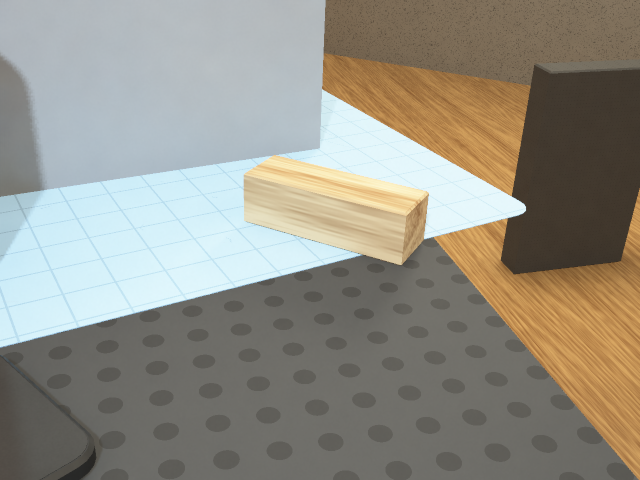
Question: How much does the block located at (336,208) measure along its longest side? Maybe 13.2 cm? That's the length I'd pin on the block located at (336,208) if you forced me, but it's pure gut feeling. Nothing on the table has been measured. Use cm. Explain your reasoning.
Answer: Depth: about 37.3 cm
Edge pixels: (244, 188), (424, 231)
Size in the image = sqrt((424 - 244)^2 + (231 - 188)^2) = 185 px
Focal length: about 760 px
Real size = depth * size in the image / focal length = 37.3 * 185 / 760 = 9.1 cm
